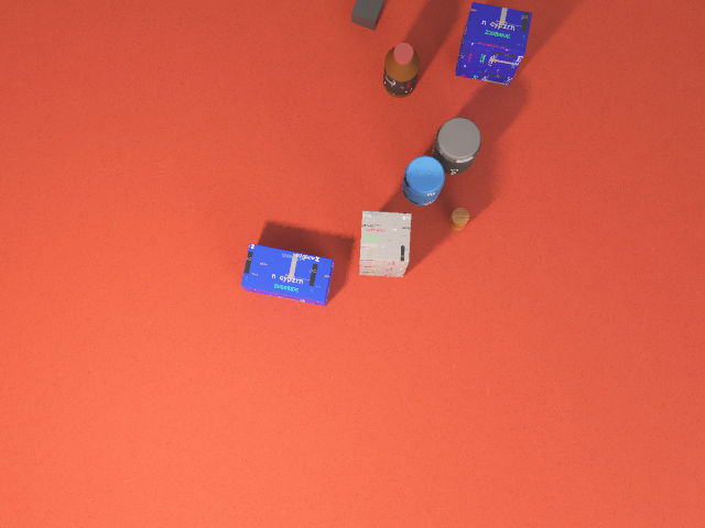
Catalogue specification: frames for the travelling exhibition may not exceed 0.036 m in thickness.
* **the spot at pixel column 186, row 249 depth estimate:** 1.69 m.
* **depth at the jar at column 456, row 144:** 1.6 m.
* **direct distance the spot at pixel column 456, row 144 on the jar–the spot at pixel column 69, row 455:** 0.79 m.
